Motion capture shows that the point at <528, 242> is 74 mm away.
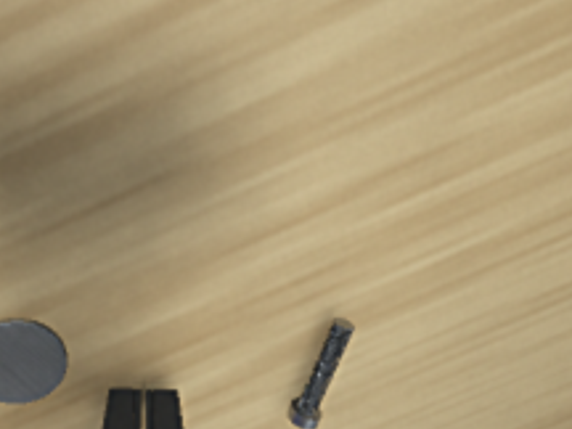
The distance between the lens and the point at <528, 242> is 74 mm.
